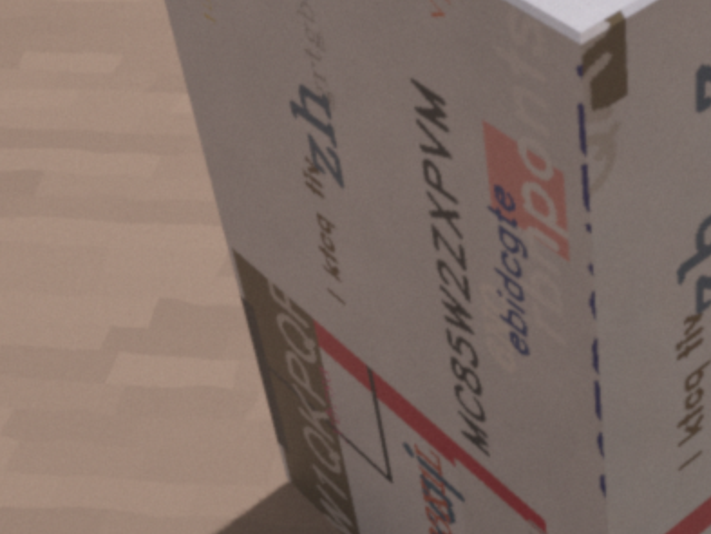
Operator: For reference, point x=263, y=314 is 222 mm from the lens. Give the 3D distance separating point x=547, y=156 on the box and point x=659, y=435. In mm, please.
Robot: Roughly 40 mm.
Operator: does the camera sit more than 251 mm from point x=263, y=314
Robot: No.
